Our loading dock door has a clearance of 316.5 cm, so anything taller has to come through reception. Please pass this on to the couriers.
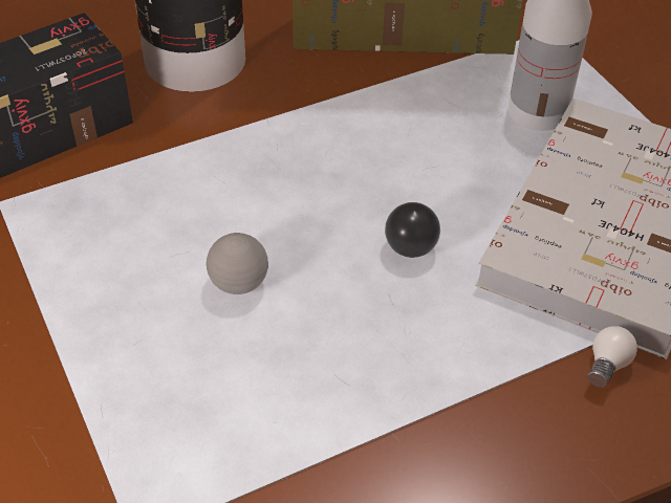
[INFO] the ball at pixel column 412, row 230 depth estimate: 72.7 cm
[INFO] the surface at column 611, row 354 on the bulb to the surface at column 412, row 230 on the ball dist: 15.8 cm
